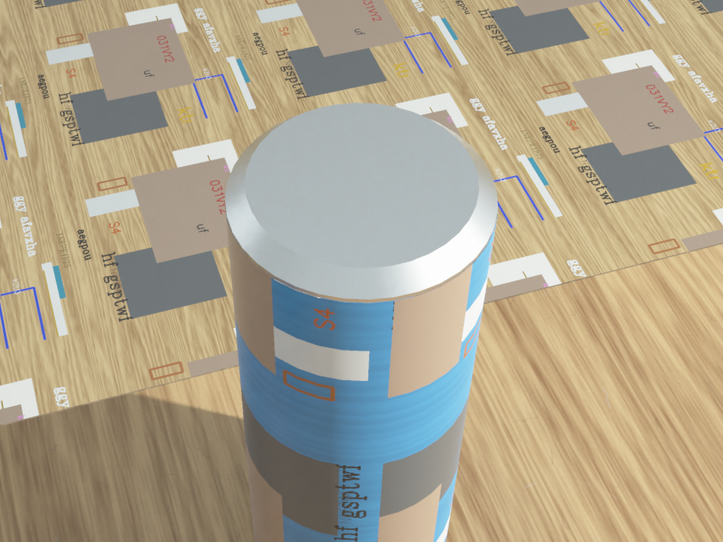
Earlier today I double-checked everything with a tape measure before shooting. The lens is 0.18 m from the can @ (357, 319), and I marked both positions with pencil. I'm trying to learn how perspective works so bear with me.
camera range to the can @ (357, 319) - 0.18 m
